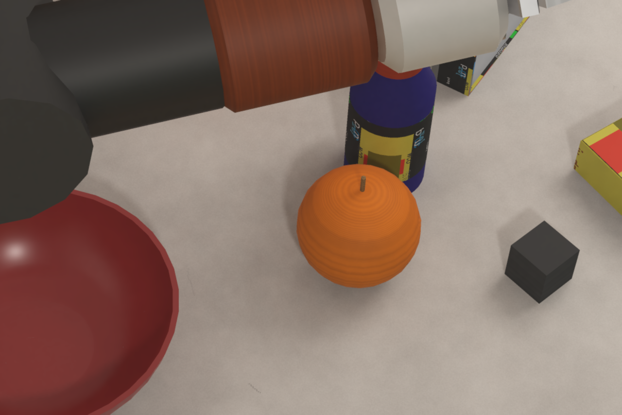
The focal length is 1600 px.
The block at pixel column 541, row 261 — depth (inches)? 33.1 inches
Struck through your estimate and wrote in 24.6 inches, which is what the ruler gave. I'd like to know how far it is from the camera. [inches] 24.6 inches
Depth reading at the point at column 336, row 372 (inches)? 24.1 inches
